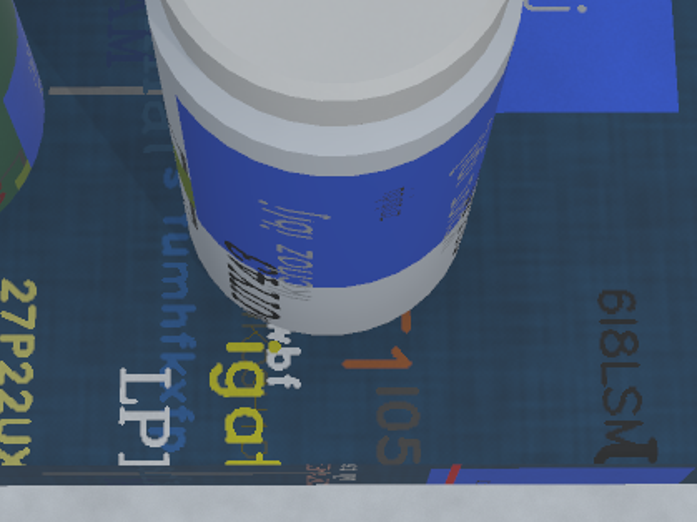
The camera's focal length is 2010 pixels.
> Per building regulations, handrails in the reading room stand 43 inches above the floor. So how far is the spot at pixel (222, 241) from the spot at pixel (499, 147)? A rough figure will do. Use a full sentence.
In the real scene, the spot at pixel (222, 241) and the spot at pixel (499, 147) are separated by 3 inches, point to point.
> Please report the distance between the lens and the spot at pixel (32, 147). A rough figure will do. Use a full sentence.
The distance between the lens and the spot at pixel (32, 147) is 17 inches.
